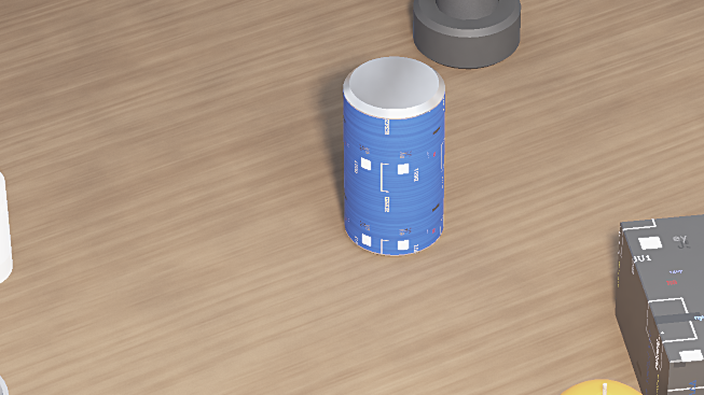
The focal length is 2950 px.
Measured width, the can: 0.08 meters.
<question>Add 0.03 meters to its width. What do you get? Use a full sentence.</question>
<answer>That would be 0.11 meters.</answer>
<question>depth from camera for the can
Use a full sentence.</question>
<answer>The distance between the lens and the can is 2.36 meters.</answer>
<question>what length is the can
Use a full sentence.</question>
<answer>The true length of the can, not its pixel size, is 0.17 meters.</answer>
